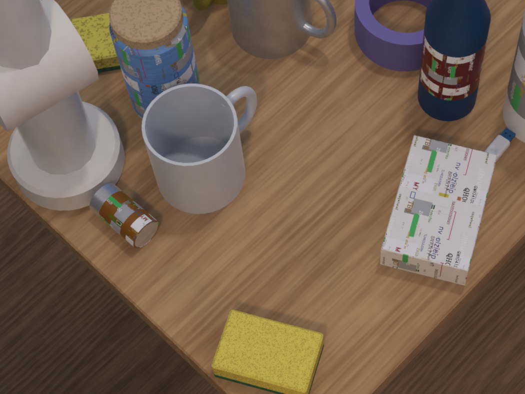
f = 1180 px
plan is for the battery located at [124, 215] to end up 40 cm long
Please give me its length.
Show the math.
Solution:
Distance ≈ 112.4 cm
Edges: (96, 191), (151, 238)
Size in the image = √((151 - 96)² + (238 - 191)²) = 72 px
Real size = distance · size in the image / focal length = 112.4 · 72 / 1180 = 6.9 cm
